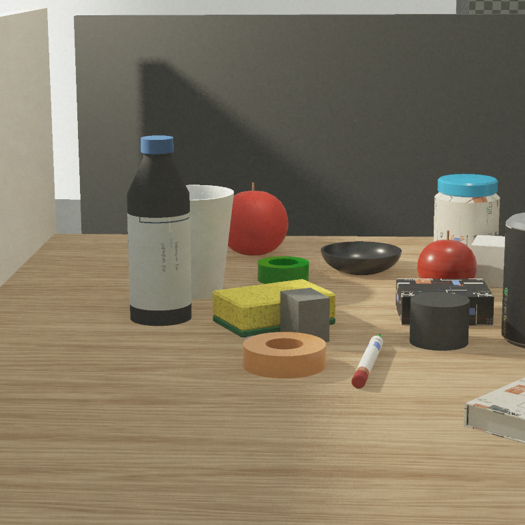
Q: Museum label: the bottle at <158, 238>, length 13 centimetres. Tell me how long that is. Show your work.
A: Actual size = 13.0 cm (given)
So the length is 13.0 cm.
